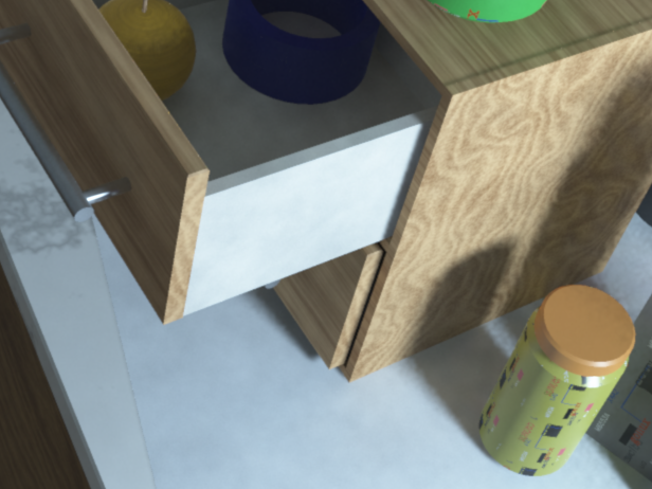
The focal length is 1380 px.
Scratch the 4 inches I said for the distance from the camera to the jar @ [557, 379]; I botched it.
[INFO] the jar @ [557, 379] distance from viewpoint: 32 inches
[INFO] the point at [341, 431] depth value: 35 inches
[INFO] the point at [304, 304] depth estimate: 36 inches
